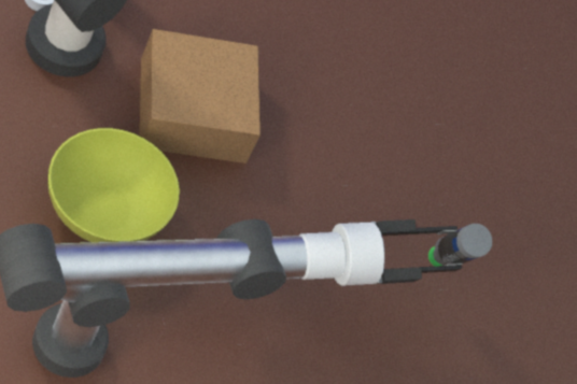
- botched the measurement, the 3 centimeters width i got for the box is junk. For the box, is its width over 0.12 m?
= Yes
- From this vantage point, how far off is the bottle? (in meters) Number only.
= 2.52
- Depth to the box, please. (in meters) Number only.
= 2.7
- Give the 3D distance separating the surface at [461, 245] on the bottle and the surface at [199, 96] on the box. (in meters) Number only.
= 0.45
